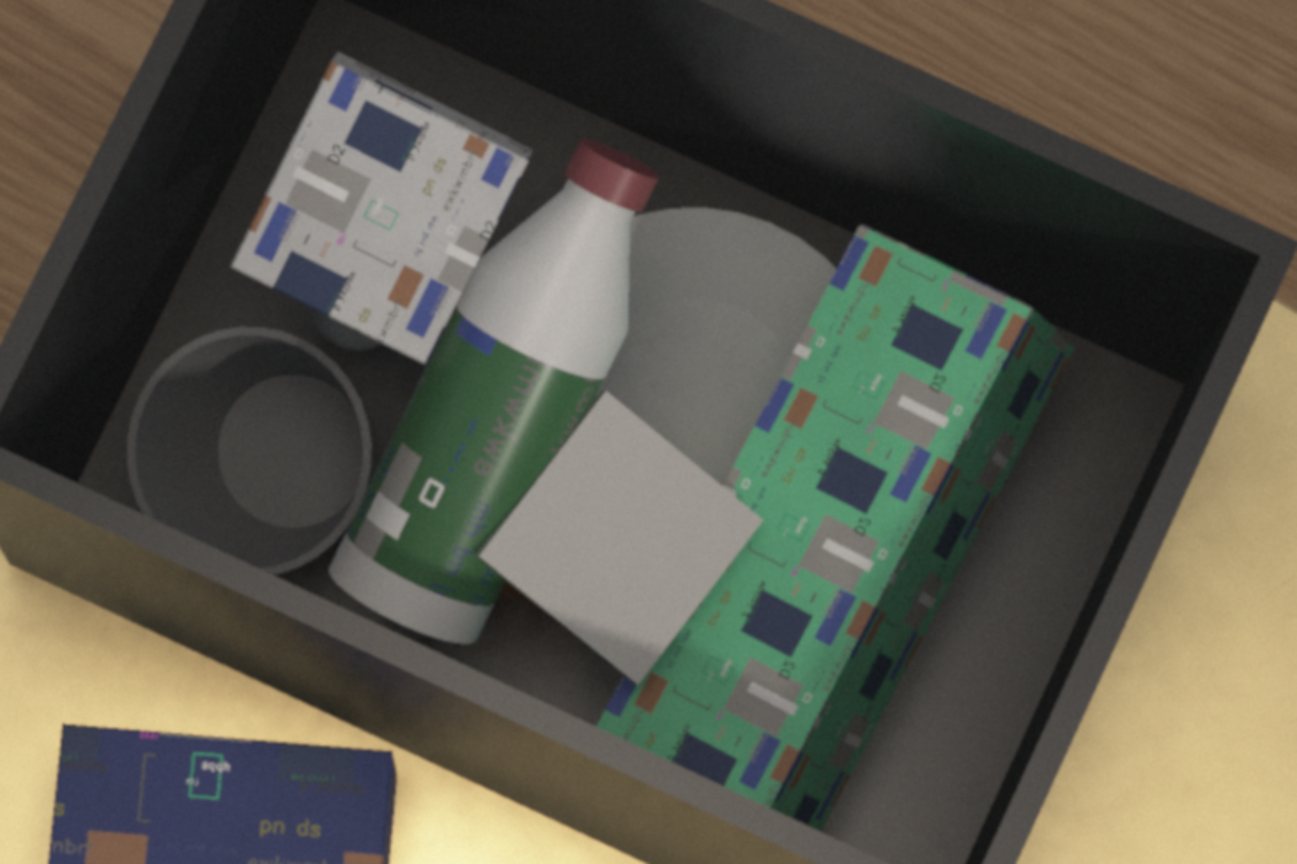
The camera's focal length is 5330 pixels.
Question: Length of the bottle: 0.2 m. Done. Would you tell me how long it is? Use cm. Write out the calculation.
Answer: Real span: about 20.0 cm (your figure)
No estimate is needed, so the answer is 20.0 cm.
